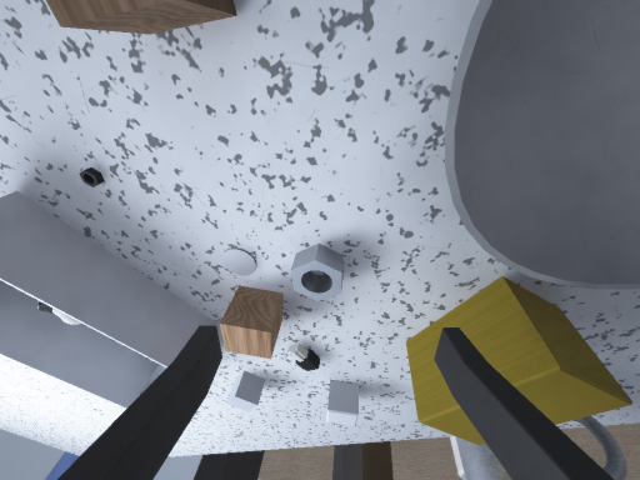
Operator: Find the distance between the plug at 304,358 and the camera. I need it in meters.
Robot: ~0.235 m.
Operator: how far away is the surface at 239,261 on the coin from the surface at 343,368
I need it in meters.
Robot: ~0.157 m.
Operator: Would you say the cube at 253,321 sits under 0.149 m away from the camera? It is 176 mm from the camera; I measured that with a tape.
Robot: Nope.
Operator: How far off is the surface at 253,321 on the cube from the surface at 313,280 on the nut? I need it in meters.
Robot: ~0.05 m.
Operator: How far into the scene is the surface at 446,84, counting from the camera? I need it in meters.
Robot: ~0.107 m.
